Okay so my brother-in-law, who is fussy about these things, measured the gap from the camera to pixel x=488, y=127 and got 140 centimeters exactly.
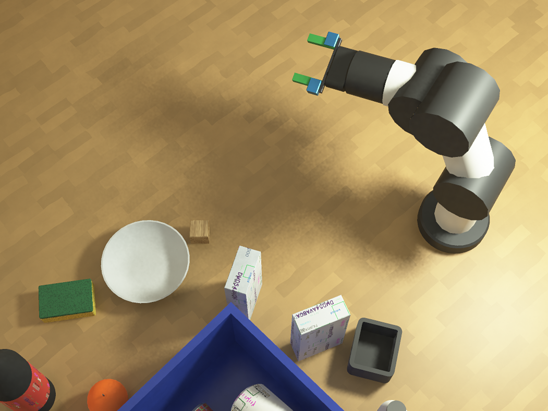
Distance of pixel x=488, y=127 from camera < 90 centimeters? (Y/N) N
